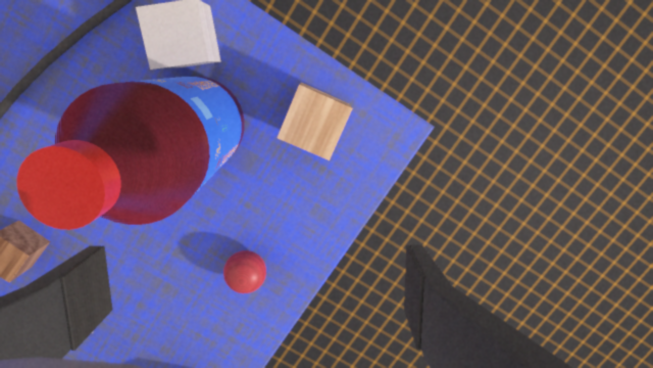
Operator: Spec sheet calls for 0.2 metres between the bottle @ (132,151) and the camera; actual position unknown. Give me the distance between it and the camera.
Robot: 0.178 metres.
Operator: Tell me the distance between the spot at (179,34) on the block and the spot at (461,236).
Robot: 1.054 metres.
